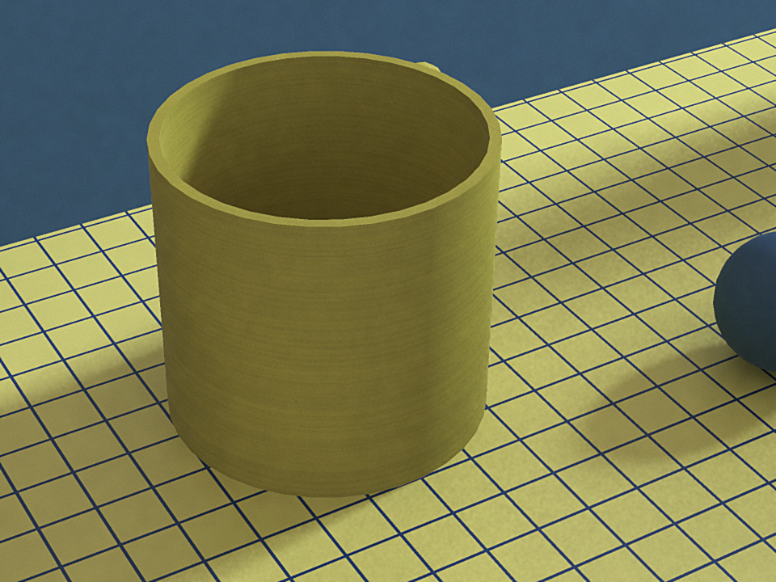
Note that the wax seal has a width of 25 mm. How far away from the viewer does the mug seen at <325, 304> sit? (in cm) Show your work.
Real size ≈ 8.5 cm
Endpoints: (158, 274), (493, 274)
Size in the image = 493 - 158 = 335 px
Focal length ≈ 1660 px
Depth = focal length * real size / size in the image = 1660 * 8.5 / 335 = 42.1 cm
